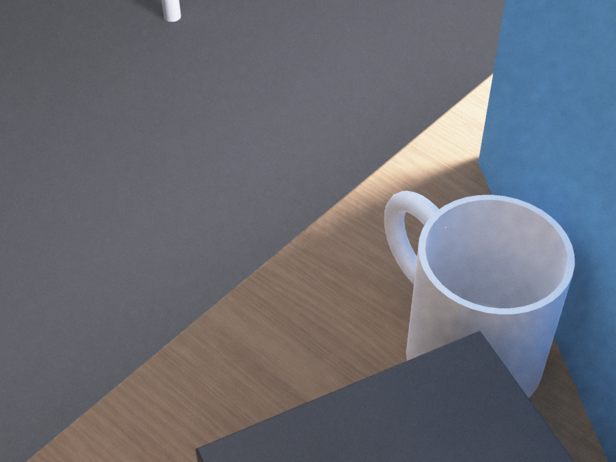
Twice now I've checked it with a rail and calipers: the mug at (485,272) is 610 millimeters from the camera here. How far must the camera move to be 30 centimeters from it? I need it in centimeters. 31
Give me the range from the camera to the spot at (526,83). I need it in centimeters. 60
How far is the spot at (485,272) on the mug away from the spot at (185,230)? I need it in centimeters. 111.9
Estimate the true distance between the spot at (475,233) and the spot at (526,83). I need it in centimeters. 9.4
